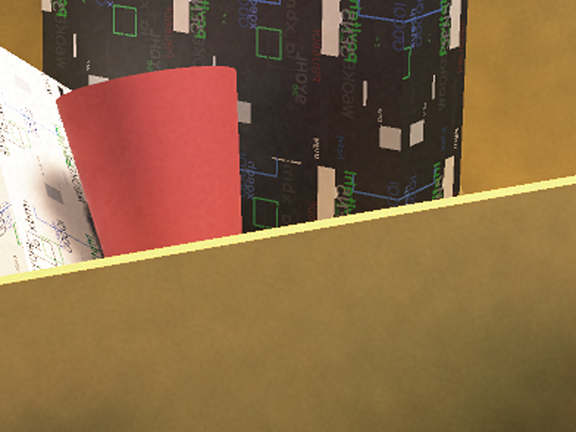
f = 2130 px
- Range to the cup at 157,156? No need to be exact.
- 36 in.
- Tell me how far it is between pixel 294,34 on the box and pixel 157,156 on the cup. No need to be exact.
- Around 4 in, point to point.
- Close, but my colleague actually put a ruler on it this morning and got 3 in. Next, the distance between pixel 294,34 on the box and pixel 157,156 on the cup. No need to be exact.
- Using the given value, 3 in.
